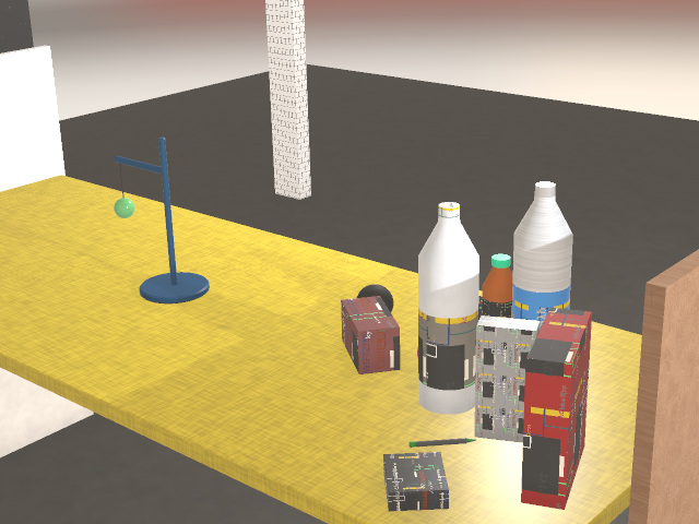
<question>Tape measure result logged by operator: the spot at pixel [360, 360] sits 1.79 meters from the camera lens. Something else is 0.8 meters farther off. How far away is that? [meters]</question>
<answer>2.59 meters</answer>
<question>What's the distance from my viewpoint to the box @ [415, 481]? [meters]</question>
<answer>1.45 meters</answer>
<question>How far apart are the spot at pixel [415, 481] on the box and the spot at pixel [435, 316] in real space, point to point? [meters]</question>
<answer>0.27 meters</answer>
